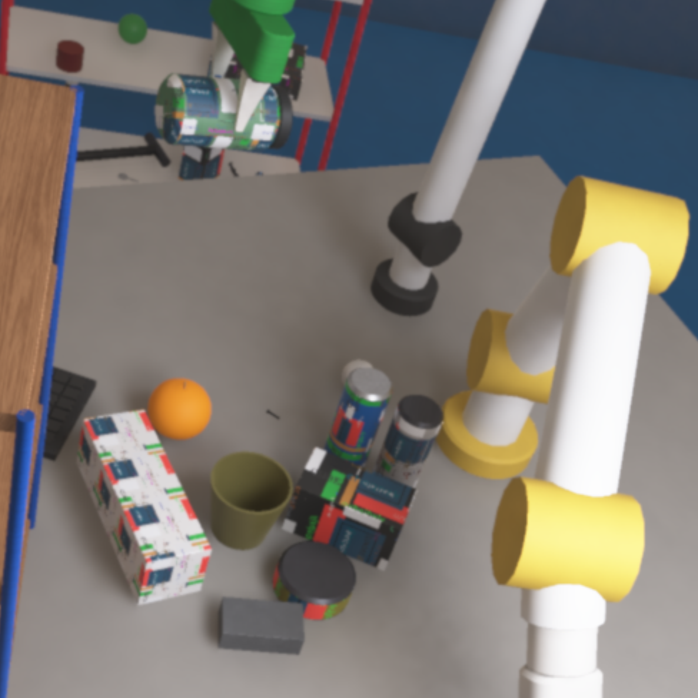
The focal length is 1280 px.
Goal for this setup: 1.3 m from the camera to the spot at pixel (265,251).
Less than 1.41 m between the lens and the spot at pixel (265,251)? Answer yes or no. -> no
